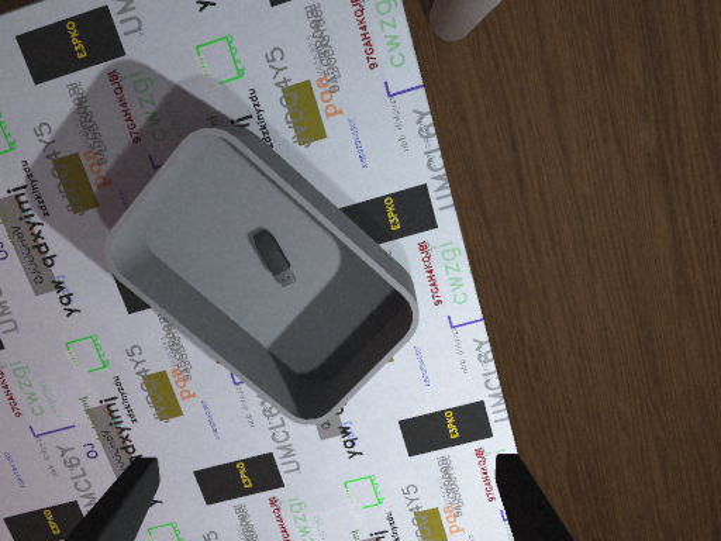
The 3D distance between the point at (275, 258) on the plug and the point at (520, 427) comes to 107 centimetres.
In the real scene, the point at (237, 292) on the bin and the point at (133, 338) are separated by 10.4 centimetres, point to point.
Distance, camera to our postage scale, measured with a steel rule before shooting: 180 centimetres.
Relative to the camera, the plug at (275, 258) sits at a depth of 47.3 centimetres.
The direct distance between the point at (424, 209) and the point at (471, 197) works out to 79.8 centimetres.
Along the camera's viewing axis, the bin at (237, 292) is 49 centimetres out.
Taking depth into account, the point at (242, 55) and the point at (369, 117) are 10.7 centimetres apart.
